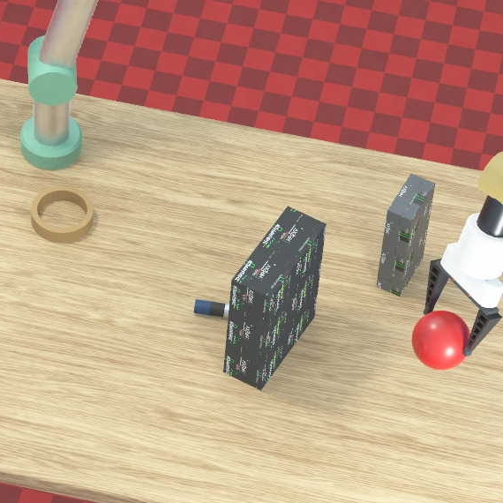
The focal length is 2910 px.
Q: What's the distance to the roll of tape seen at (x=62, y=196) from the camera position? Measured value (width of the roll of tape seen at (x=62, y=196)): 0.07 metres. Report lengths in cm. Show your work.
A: True size ≈ 7.0 cm (your figure)
Edges: (31, 214), (93, 214)
Size in pixels = 93 - 31 = 62 px
Depth = focal length · true size / size in pixels = 2910 · 7.0 / 62 = 328.5 cm
